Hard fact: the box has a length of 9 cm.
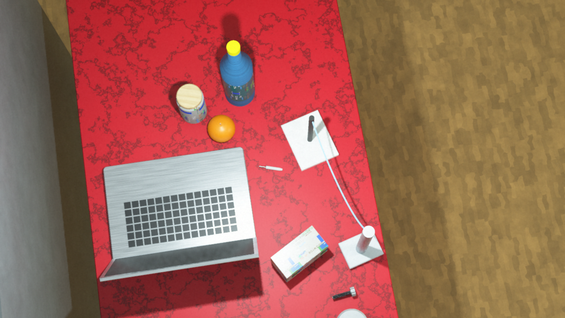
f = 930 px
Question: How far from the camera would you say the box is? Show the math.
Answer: Real size ≈ 9.0 cm, as given
Endpoints: (277, 270), (321, 236)
Apparent size = sqrt((321 - 277)^2 + (270 - 236)^2) = 56 px
Distance = focal length * real size / apparent size = 930 * 9.0 / 56 = 149.5 cm
